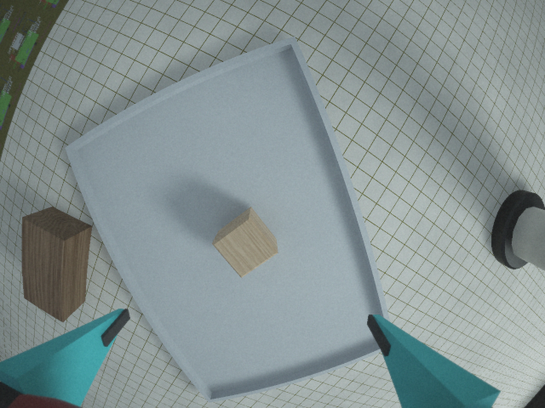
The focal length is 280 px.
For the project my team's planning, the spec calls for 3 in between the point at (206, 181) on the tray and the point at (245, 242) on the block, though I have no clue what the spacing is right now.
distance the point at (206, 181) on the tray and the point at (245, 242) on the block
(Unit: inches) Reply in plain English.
In the real scene, the point at (206, 181) on the tray and the point at (245, 242) on the block are separated by 2.4 in, point to point.

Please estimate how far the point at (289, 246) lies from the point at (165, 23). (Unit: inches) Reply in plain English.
Between the point at (289, 246) and the point at (165, 23), the distance is 8.6 in.

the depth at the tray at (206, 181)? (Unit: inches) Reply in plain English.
Relative to the camera, the tray at (206, 181) sits at a depth of 8.5 in.

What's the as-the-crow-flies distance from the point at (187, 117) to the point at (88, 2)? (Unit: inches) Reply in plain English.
From the point at (187, 117) to the point at (88, 2) it is 6.7 in.

